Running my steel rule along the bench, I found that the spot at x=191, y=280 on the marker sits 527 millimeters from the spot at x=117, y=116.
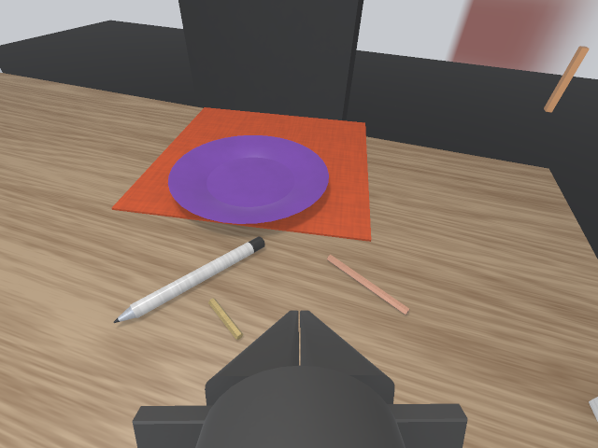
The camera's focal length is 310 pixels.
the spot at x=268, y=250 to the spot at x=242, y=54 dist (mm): 2168
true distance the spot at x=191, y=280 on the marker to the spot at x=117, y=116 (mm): 527
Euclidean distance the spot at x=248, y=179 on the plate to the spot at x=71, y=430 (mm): 366
